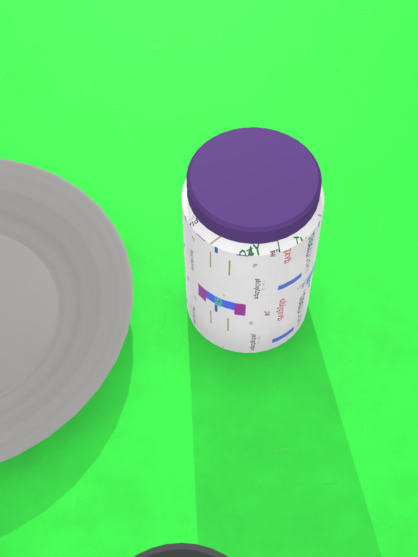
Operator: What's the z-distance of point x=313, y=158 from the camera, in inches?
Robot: 20.4
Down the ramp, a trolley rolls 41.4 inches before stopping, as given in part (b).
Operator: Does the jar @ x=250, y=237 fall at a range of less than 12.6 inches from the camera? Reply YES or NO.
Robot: NO
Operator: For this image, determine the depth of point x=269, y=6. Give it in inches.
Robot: 31.5
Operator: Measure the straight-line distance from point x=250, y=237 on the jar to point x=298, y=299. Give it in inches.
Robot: 3.5
